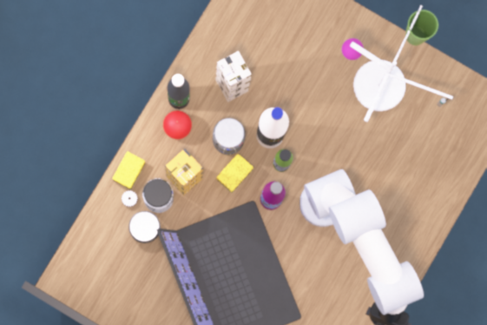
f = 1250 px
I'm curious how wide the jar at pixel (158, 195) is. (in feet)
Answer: ~0.3 ft
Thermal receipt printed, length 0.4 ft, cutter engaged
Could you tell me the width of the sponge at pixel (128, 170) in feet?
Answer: ~0.2 ft
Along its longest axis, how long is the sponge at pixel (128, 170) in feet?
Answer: ~0.3 ft
